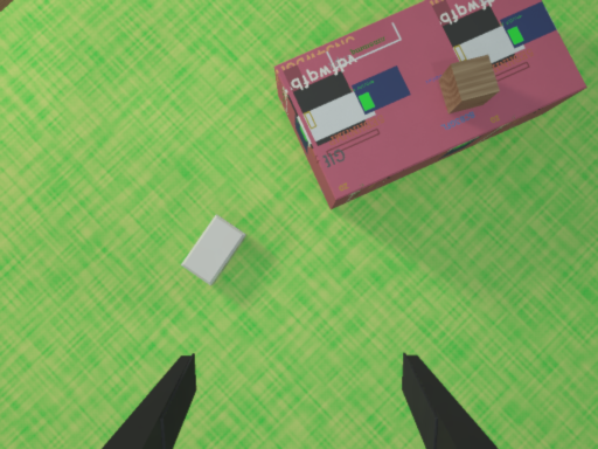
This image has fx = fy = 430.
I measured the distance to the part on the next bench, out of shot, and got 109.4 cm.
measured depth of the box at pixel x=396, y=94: 22.9 cm
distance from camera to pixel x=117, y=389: 25.9 cm
